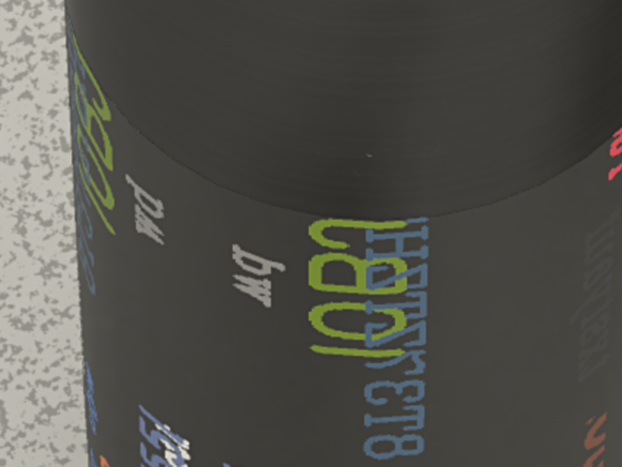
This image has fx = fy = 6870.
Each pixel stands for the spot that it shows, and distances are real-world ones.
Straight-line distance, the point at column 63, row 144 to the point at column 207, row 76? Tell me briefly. About 215 mm.
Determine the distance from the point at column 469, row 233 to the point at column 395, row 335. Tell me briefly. Close to 25 mm.
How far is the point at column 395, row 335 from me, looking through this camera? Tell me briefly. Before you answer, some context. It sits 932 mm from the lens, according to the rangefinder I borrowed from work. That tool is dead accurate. 932 mm.
